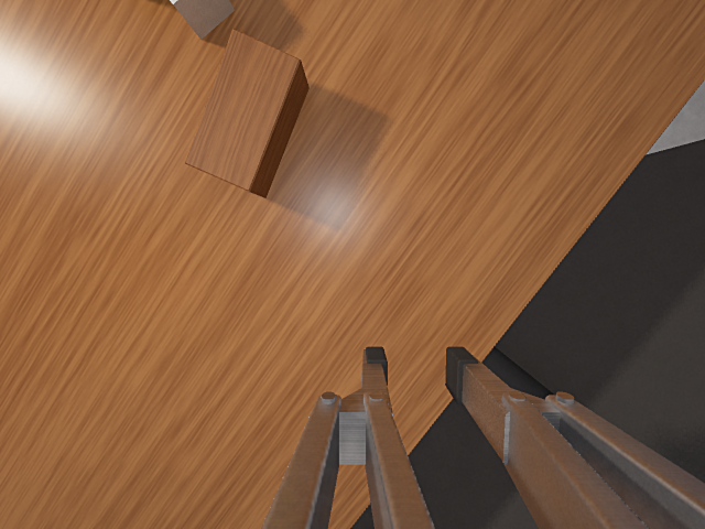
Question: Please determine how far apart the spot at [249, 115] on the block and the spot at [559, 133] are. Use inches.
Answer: 9.8

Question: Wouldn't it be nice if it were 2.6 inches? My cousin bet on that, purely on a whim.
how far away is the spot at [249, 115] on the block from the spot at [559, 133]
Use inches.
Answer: 9.8

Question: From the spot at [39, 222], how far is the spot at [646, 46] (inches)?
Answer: 20.9

